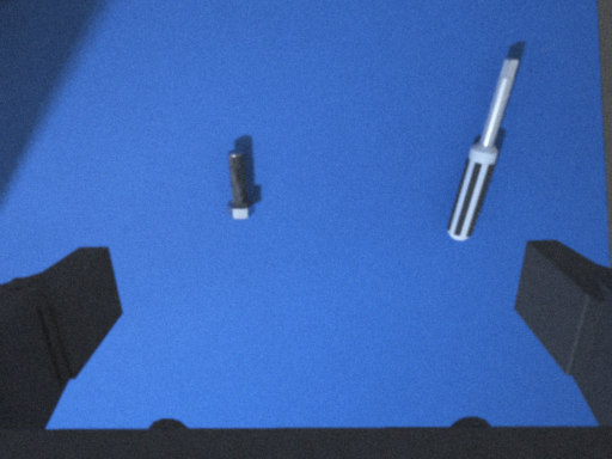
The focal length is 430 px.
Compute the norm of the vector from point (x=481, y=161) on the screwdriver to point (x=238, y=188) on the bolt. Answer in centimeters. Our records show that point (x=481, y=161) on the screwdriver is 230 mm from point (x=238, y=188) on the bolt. 23
